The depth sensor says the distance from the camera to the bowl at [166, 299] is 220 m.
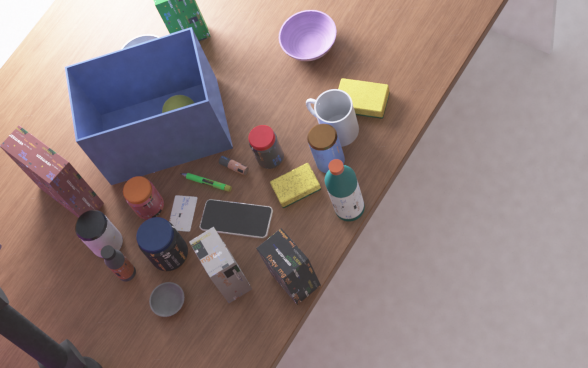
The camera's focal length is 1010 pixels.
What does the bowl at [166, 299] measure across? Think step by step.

220 m can't be right, so I'll go by the picture.
Distance ≈ 220.0 cm
Opposite edges: (149, 299), (183, 299)
Apparent span = 183 - 149 = 34 px
Physical span = distance × apparent span / focal length = 220.0 × 34 / 1010 = 7.4 cm
